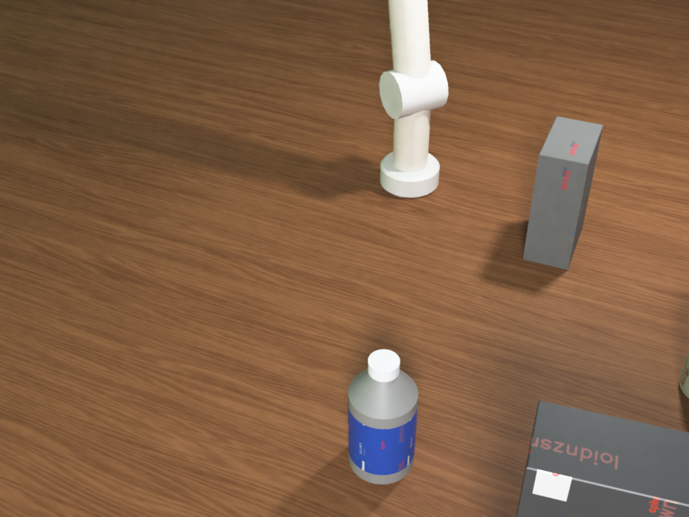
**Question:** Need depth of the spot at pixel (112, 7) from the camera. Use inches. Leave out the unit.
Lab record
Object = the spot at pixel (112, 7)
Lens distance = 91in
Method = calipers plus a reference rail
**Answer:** 91

